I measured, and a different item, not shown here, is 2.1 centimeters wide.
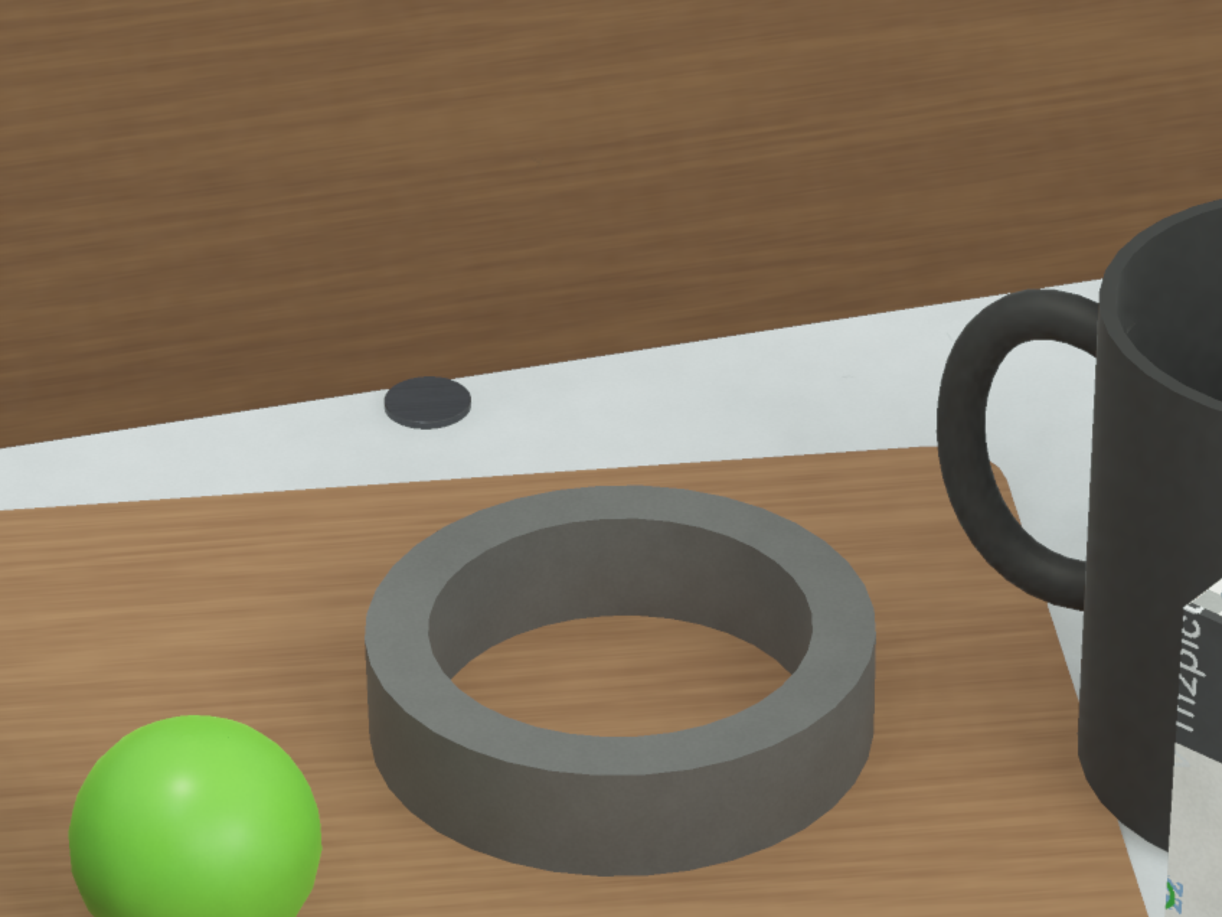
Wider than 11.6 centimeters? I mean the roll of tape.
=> No
